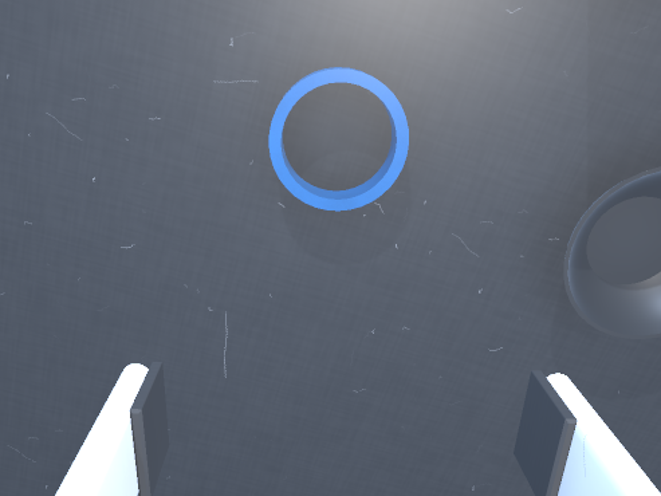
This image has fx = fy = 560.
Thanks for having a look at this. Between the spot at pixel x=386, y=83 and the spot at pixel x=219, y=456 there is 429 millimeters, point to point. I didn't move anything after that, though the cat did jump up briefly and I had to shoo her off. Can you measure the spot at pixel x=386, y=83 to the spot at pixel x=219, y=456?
429 millimeters
